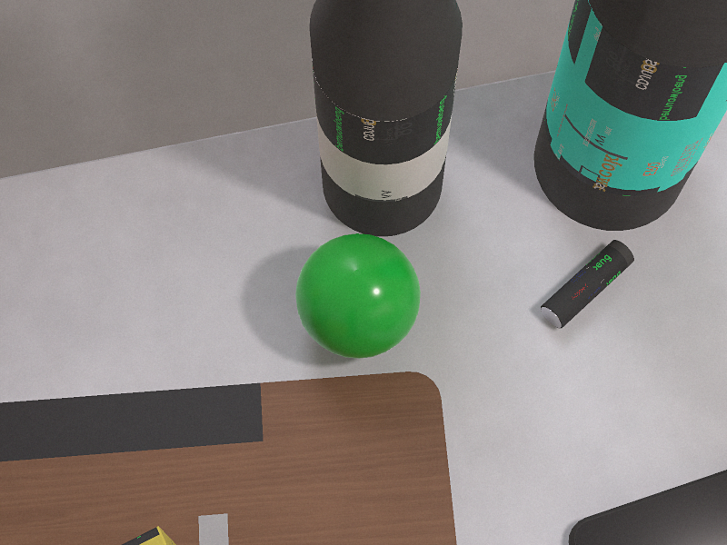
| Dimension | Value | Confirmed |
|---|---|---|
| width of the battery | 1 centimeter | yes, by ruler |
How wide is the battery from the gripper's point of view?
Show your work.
Physical size = 1.0 cm (given)
There's nothing to calculate: the width is 1.0 cm.
